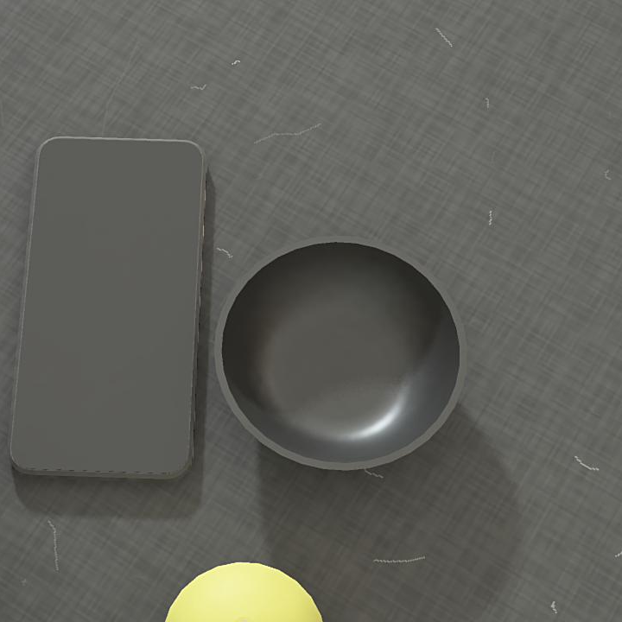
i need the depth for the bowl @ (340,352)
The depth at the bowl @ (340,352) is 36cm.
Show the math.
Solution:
Depth = 36.0 cm (as stated)
So the depth is 36.0 cm.
